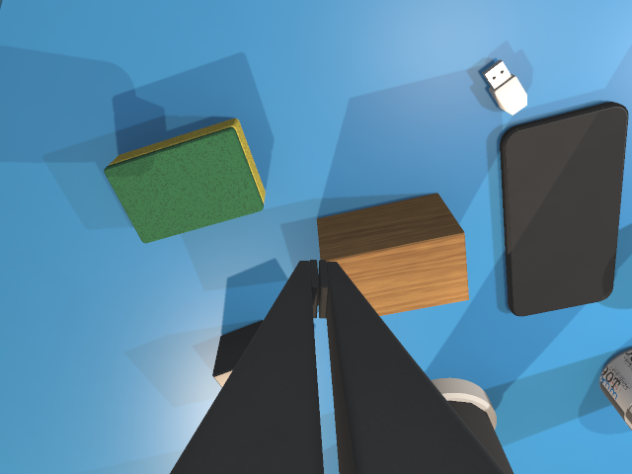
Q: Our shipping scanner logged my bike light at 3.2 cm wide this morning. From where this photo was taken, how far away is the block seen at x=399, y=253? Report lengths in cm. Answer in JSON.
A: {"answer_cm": 27.9}
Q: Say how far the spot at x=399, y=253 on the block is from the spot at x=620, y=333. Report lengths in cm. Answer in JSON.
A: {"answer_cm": 24.7}
